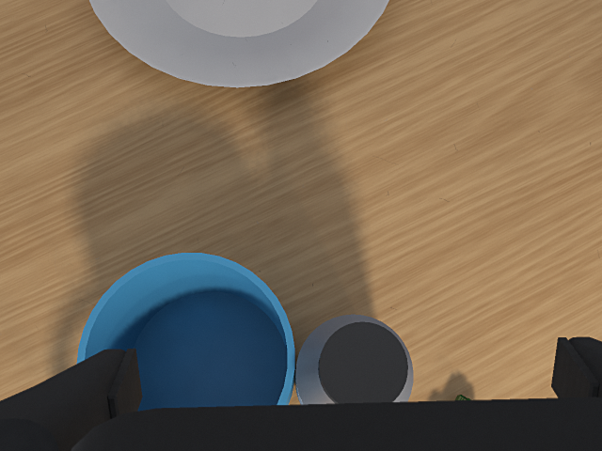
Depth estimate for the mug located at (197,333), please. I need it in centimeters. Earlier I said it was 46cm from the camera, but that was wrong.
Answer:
33.7
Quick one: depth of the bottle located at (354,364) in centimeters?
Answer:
22.3
